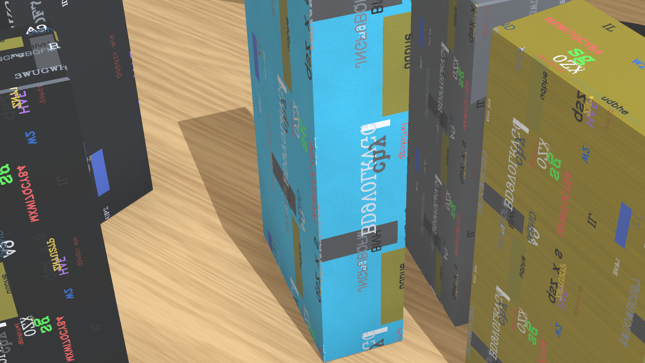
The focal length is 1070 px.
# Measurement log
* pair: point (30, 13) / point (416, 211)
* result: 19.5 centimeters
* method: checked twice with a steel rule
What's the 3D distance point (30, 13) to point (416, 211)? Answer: 19.5 centimeters
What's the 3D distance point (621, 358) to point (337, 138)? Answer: 12.8 centimeters
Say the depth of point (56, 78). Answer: 33.7 centimeters
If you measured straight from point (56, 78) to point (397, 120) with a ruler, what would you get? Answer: 13.1 centimeters
